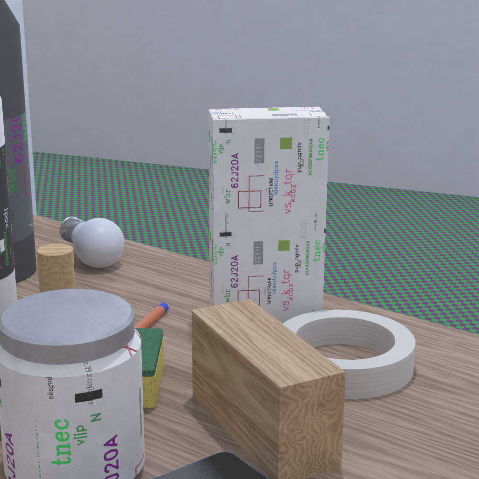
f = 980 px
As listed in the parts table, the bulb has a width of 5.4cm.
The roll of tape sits 95cm from the camera.
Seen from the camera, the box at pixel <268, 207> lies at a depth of 93.6cm.
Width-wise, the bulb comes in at 5.4cm.
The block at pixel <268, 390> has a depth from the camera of 72.1cm.
